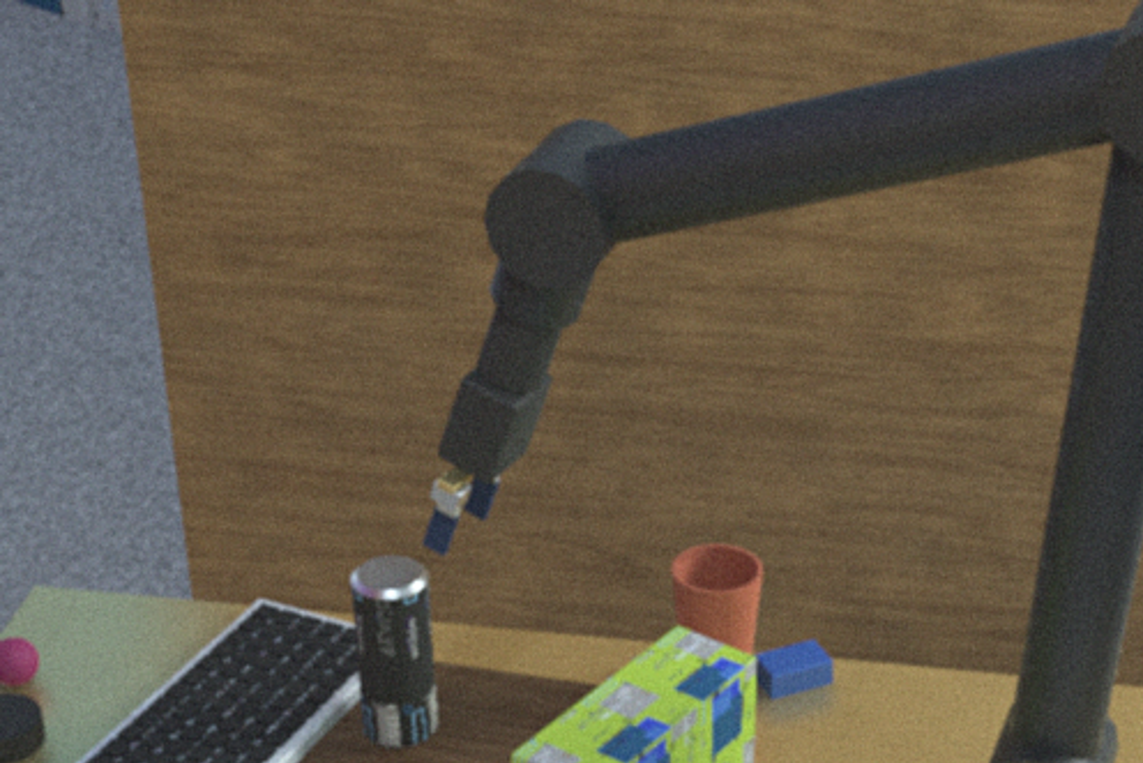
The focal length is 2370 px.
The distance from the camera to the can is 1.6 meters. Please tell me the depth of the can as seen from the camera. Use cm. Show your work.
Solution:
Depth ≈ 160.0 cm (as stated)
Answer: 160.0 cm
